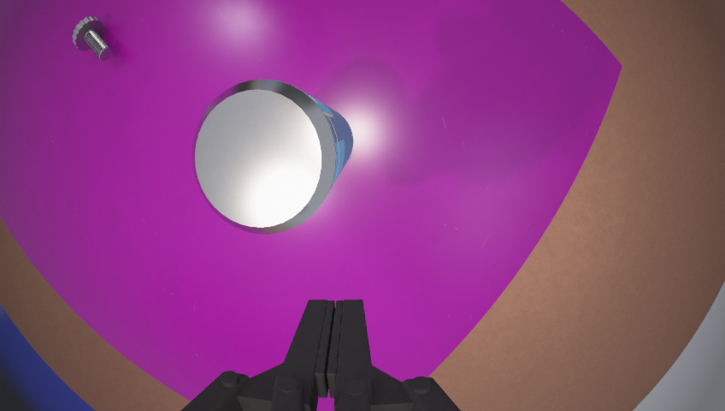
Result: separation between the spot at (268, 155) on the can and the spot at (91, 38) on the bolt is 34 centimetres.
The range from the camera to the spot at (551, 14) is 20.5 centimetres.
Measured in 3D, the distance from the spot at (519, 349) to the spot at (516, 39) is 191.2 centimetres.
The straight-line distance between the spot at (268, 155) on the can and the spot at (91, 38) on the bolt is 34 centimetres.
